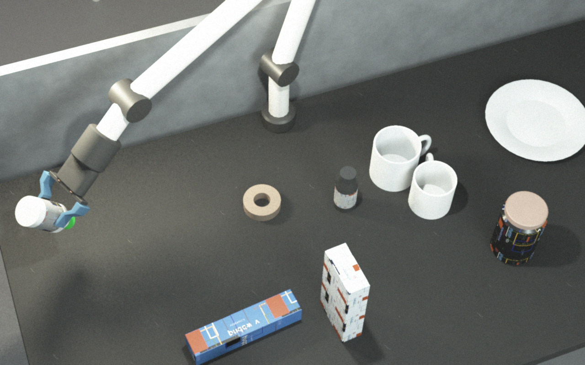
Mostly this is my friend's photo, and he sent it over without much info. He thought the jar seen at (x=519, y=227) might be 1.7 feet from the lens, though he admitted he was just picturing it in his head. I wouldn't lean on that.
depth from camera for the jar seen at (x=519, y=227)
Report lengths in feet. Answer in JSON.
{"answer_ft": 5.6}
